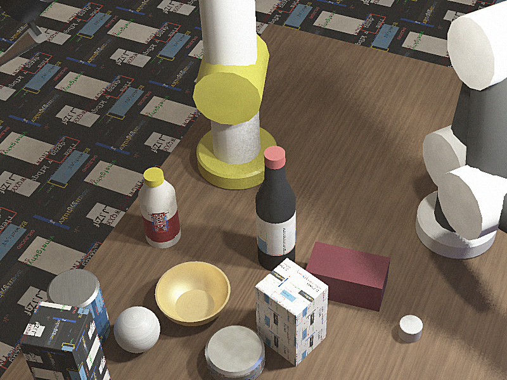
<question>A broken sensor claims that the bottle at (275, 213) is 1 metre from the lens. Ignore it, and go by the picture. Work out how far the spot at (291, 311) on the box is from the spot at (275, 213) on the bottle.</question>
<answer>Close to 0.167 metres.</answer>
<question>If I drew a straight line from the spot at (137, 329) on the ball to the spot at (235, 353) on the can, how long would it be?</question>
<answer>Straight line: 0.143 metres.</answer>
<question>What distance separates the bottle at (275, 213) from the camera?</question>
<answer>Close to 1.237 metres.</answer>
